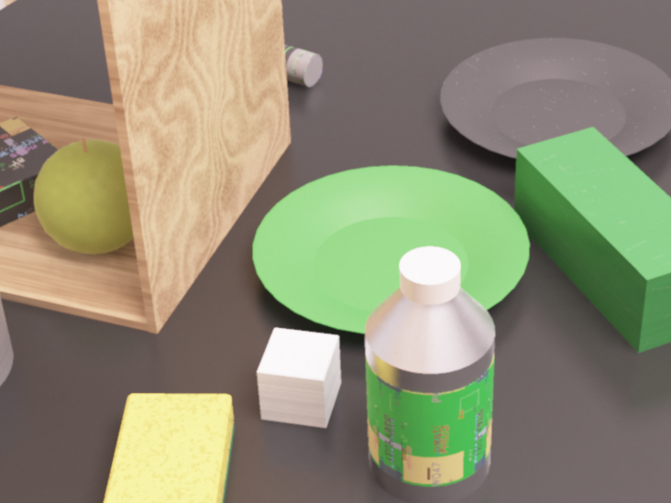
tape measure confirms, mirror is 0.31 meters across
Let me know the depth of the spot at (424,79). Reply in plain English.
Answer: The camera depth at the spot at (424,79) is 1.133 meters.
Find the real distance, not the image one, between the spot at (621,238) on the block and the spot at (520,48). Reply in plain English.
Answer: A string stretched from the spot at (621,238) on the block to the spot at (520,48) would measure 0.301 meters.
